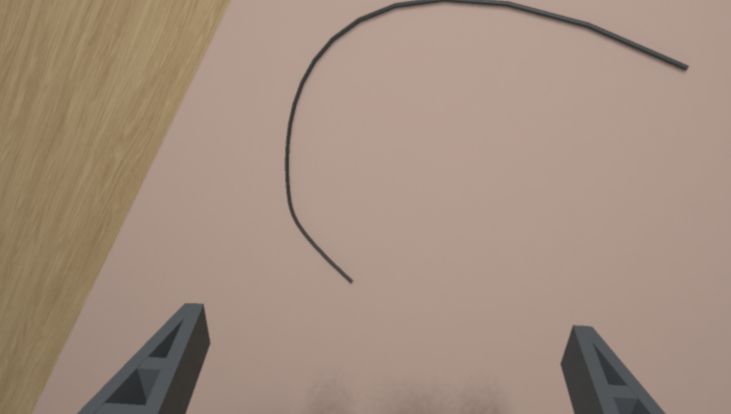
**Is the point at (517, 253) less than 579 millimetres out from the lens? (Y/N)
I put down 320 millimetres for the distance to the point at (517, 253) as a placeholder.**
Y

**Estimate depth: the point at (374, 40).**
358 millimetres

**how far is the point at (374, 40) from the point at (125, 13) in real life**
1241 millimetres

